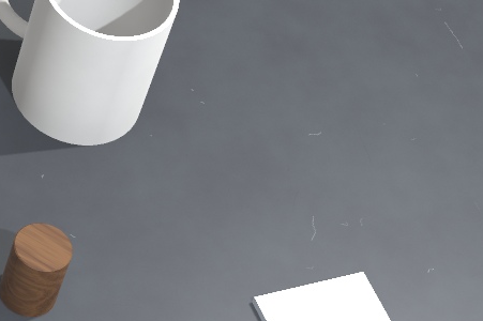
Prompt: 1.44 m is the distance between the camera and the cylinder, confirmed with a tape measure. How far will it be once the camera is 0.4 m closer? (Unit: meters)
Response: That comes to 1.04 m.

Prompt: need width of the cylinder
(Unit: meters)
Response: 0.04 m

